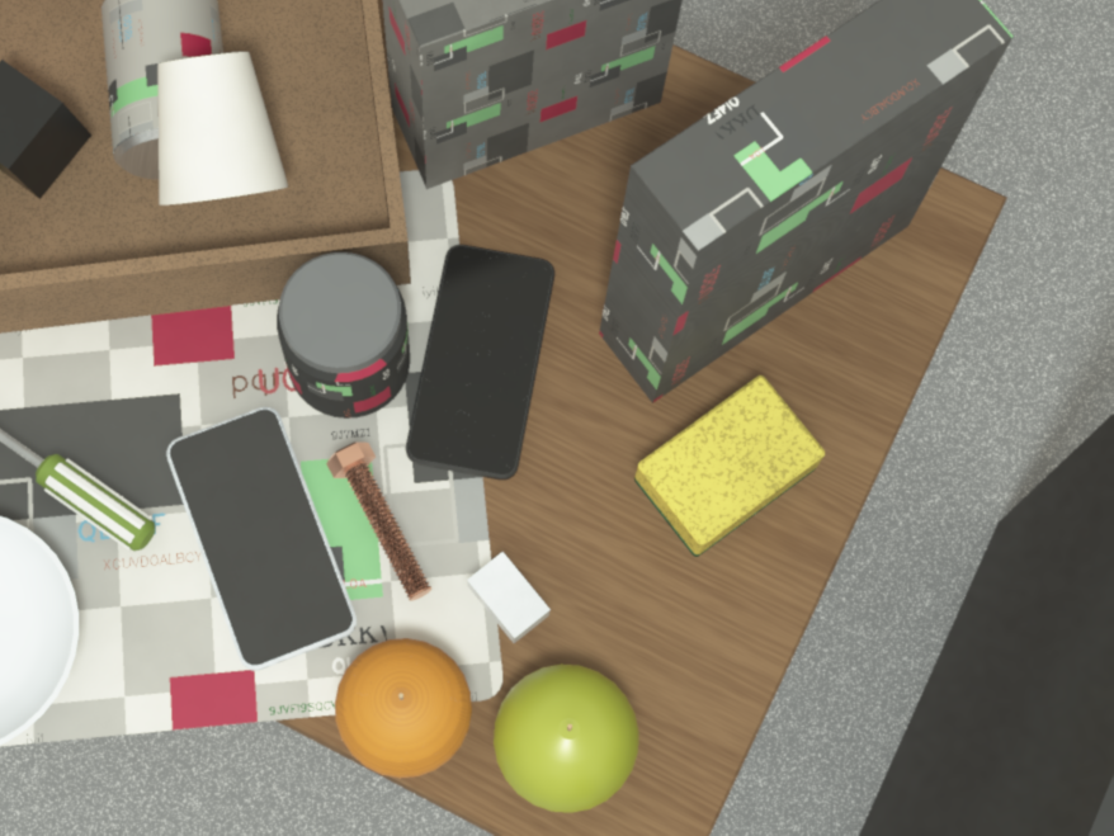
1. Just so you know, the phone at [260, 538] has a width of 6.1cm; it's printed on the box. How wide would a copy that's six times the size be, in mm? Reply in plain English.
That would be 366 mm.
